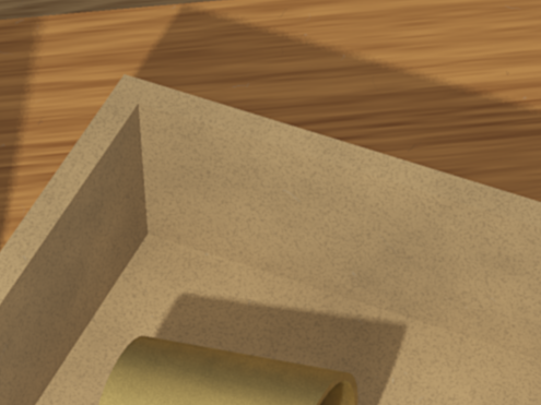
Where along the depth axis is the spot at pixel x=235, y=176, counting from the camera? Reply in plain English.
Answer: Depth: 118.2 centimetres.
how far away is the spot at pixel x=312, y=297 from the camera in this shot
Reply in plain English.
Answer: About 120.4 centimetres from the camera.
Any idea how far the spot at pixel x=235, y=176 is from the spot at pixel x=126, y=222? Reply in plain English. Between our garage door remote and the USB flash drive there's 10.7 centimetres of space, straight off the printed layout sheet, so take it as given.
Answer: That's roughly 5 centimetres.
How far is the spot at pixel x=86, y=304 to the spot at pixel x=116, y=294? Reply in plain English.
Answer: Estimated: 2.1 centimetres.
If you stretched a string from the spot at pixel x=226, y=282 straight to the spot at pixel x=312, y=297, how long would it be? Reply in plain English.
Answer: 3.4 centimetres or so.
